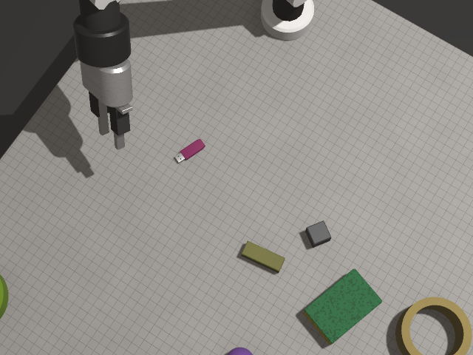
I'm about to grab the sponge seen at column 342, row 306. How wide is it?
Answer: Around 6.2 centimeters
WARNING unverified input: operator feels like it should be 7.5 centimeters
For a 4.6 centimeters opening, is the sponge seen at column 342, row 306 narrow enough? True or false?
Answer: False
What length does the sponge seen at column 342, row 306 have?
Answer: Around 9.9 centimeters
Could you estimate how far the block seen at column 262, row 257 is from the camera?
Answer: Around 121.3 centimeters
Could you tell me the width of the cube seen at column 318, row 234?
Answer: Around 3.2 centimeters
